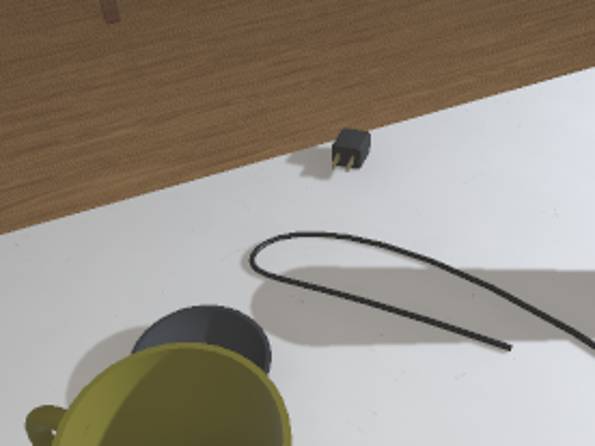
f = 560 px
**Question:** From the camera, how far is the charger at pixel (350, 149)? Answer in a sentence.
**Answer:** Its depth is about 19 in.

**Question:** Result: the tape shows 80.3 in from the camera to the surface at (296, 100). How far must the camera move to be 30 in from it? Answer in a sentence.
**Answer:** That would be 50.3 in.

